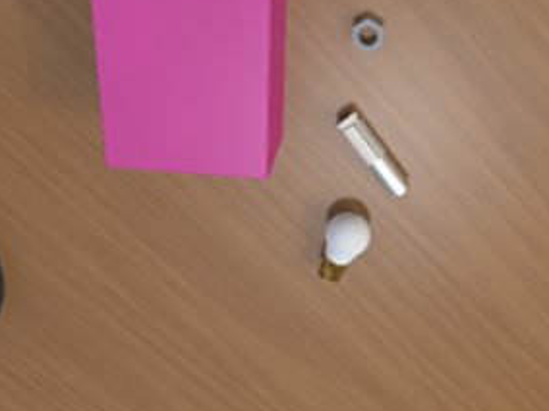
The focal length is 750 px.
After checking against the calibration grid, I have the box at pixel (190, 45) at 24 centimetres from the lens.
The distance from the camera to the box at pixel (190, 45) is 24 centimetres.
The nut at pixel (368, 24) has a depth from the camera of 26.5 centimetres.
